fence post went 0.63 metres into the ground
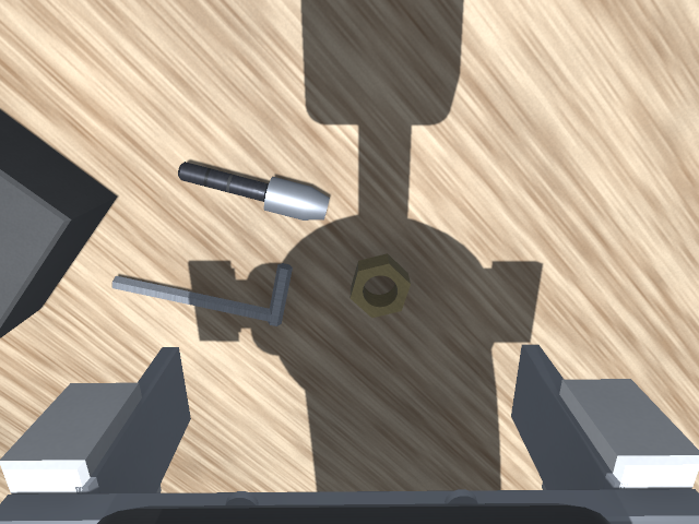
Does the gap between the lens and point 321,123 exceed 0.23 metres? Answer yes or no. No.
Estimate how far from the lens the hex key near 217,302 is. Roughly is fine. 0.17 metres.
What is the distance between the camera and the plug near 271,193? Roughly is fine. 0.15 metres.
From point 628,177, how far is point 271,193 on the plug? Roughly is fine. 0.12 metres.
